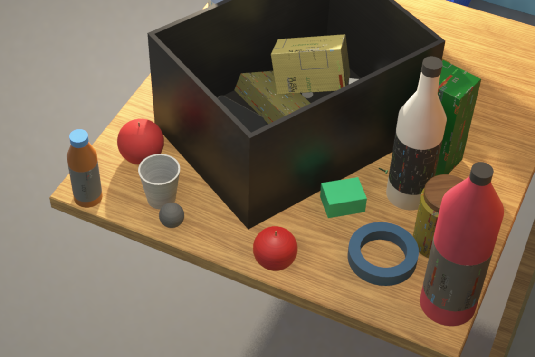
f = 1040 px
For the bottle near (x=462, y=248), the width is 0.09 m.
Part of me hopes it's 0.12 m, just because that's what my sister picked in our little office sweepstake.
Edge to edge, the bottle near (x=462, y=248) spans 0.09 m.
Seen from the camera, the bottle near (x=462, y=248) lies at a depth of 1.47 m.
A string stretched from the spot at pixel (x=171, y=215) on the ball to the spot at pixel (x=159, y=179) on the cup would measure 0.1 m.
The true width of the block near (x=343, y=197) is 0.07 m.
